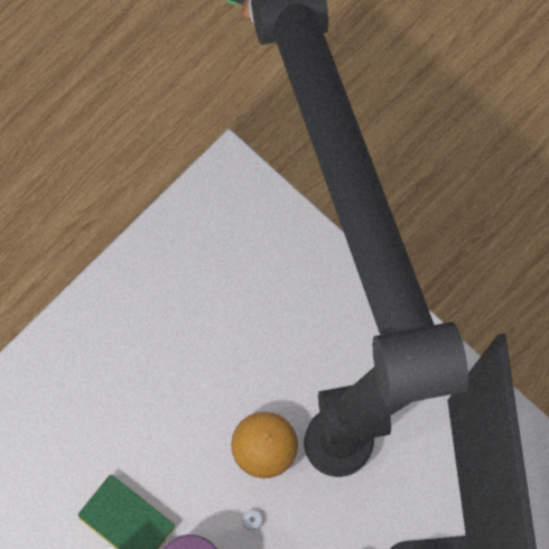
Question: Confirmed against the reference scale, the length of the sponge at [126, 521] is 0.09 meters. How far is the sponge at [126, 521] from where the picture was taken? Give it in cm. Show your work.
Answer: Actual size = 9.0 cm (as stated)
Opposite edges: (93, 494), (159, 547)
Size in the image = √((159 − 93)² + (547 − 494)²) = 85 px
Focal length ≈ 1740 px
Distance = focal length × actual size ÷ size in the image = 1740 × 9.0 ÷ 85 = 184.2 cm
